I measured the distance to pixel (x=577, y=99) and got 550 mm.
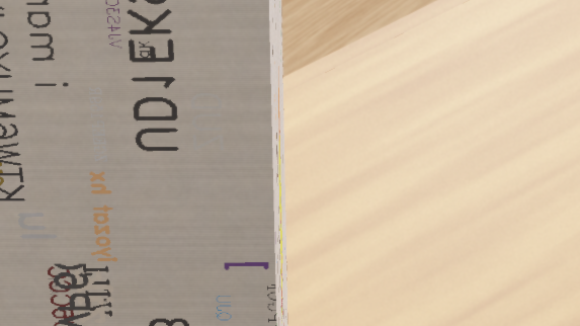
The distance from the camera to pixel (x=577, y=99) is 550 mm.
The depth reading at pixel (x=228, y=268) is 297 mm.
